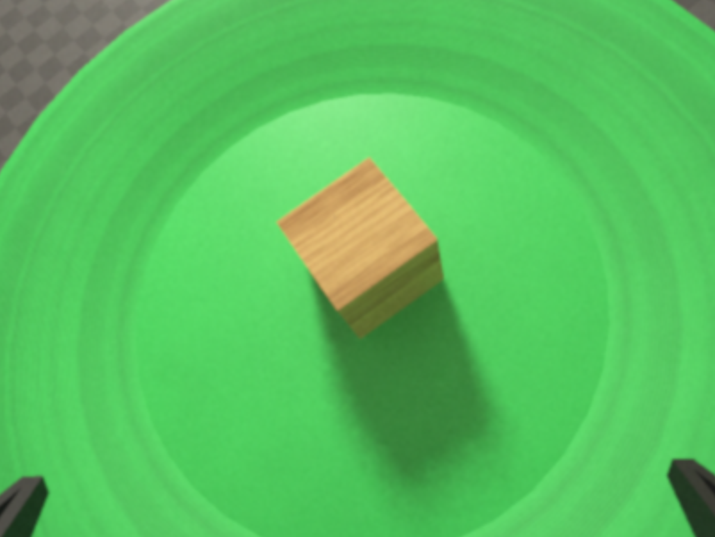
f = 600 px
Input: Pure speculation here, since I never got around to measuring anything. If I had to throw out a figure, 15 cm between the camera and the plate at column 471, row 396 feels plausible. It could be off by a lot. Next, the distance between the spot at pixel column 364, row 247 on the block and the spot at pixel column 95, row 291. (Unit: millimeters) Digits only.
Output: 102
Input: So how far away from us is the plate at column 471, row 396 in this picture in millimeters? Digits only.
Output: 175
